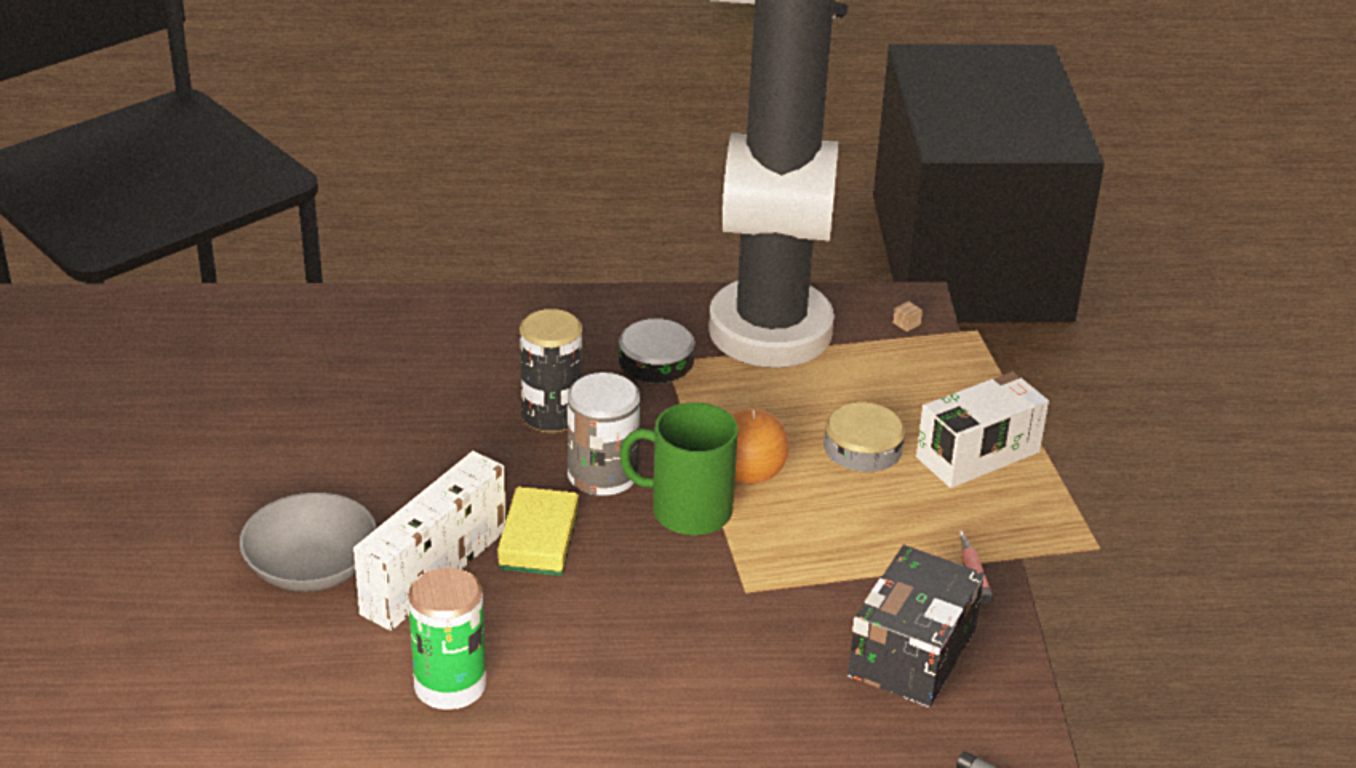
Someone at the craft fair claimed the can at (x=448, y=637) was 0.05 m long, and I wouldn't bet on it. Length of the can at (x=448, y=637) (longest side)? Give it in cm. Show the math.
Depth ≈ 180.4 cm
Opposite edges: (443, 568), (450, 707)
Apparent size = √((450 − 443)² + (707 − 568)²) = 139 px
Focal length ≈ 2000 px
Actual size = depth × apparent size / focal length = 180.4 × 139 / 2000 = 12.5 cm
